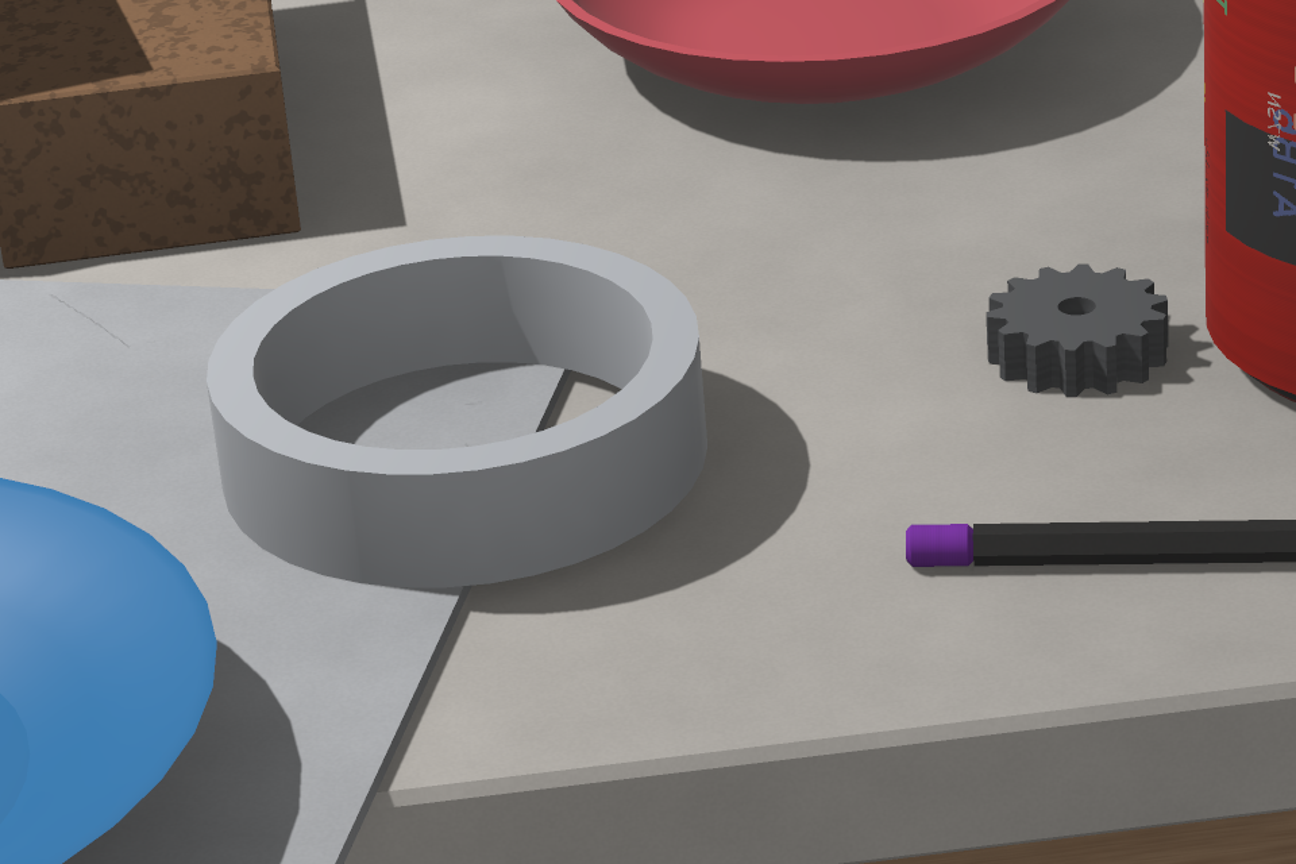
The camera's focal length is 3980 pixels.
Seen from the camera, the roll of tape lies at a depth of 0.715 m.
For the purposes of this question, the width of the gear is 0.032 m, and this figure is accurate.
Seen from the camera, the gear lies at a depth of 0.707 m.
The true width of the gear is 0.032 m.
